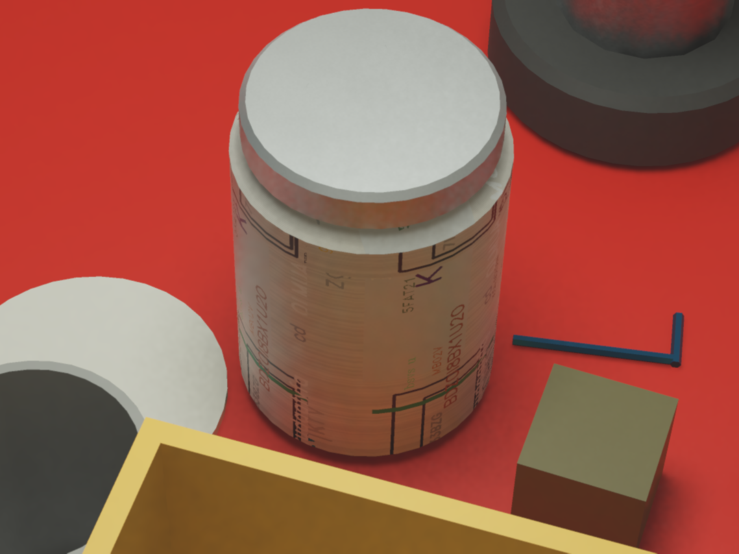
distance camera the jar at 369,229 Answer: 59cm
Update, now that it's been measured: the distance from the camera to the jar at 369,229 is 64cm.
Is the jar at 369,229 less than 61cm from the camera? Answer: no
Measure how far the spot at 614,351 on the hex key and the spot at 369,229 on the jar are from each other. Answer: 15cm
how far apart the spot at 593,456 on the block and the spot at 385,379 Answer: 7cm
